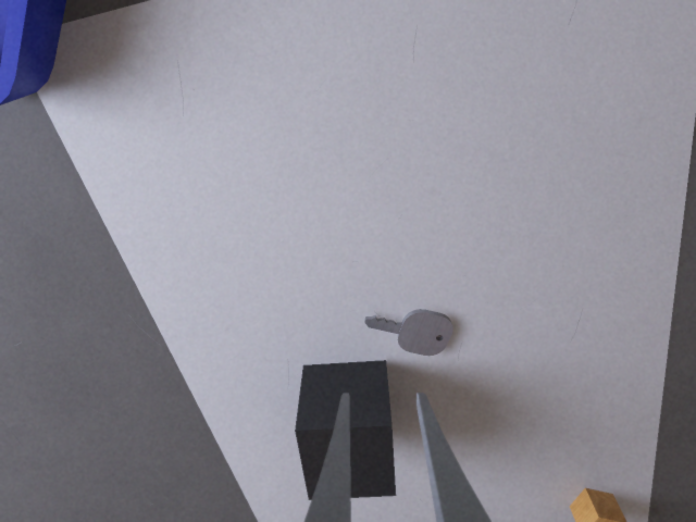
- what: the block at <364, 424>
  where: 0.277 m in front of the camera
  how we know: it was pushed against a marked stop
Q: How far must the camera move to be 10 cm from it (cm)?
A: 17.7 cm
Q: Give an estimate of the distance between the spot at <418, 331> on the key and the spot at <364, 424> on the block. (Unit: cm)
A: 6.6 cm
